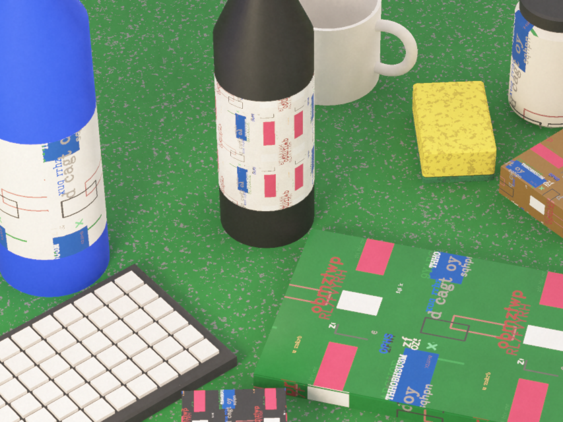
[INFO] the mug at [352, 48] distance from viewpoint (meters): 1.77
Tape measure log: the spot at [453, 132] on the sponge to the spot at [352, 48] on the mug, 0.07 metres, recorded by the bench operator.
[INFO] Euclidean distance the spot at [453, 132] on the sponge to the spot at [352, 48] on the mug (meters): 0.07
